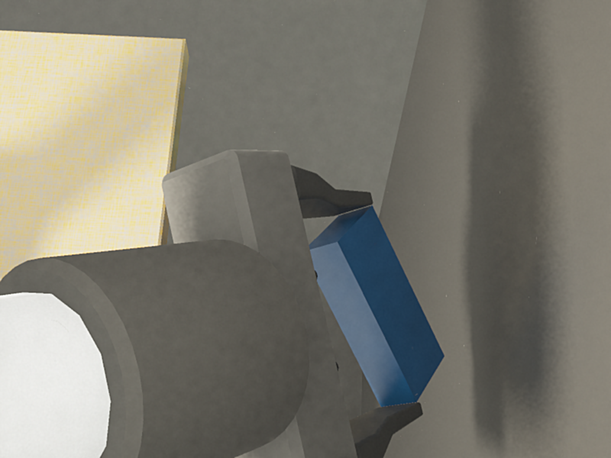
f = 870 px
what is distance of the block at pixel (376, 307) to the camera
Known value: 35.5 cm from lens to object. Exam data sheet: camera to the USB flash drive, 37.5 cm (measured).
35.5 cm

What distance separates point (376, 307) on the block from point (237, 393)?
12.1 cm

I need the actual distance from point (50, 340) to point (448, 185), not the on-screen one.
35.8 cm

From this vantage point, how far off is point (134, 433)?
21.6 cm

